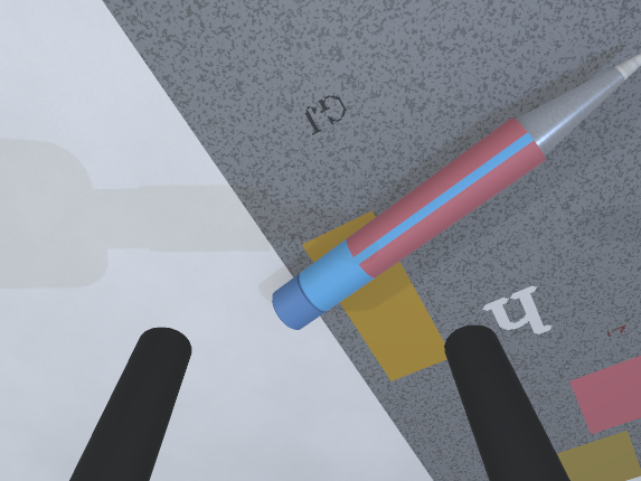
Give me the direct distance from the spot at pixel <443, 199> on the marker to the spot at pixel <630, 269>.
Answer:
approximately 9 cm
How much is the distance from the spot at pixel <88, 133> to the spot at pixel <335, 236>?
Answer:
approximately 9 cm
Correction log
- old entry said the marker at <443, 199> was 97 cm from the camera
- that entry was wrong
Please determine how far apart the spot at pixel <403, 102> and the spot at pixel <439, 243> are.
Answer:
approximately 5.5 cm
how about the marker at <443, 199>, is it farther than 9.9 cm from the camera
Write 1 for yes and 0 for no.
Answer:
1
